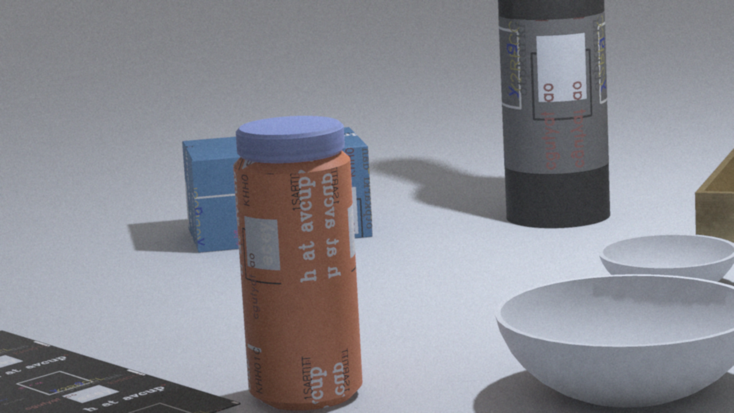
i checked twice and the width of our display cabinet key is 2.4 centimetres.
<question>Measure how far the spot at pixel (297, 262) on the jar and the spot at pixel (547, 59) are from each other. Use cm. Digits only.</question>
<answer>42.7</answer>
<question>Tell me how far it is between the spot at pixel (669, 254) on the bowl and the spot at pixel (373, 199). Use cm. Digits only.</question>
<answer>33.2</answer>
